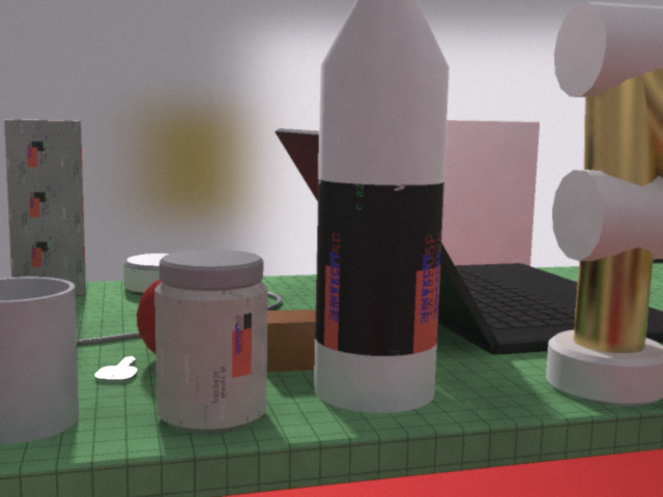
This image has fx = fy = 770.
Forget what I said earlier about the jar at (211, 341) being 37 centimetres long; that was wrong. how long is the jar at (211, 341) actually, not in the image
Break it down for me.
Distance from the camera: about 48.8 cm
Edge pixels: (211, 250), (211, 433)
Size in the image = 433 - 250 = 183 px
True size = distance from the camera * size in the image / focal length = 48.8 * 183 / 770 = 11.6 cm
